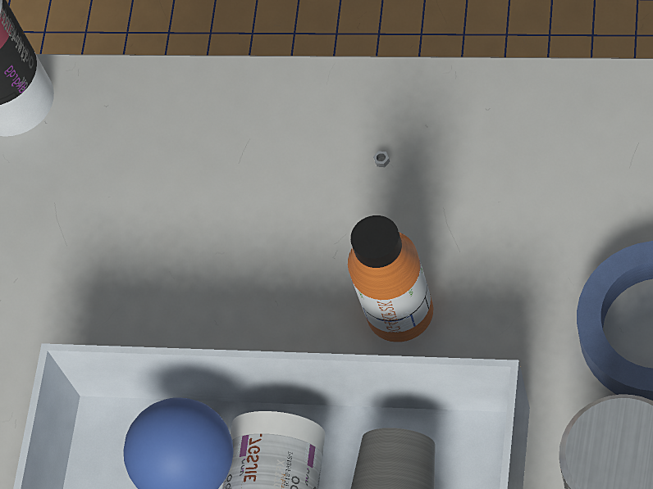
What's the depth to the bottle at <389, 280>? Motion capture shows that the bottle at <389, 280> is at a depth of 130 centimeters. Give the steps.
Depth ≈ 130.0 cm (as stated)
No estimate is needed, so the answer is 130.0 cm.
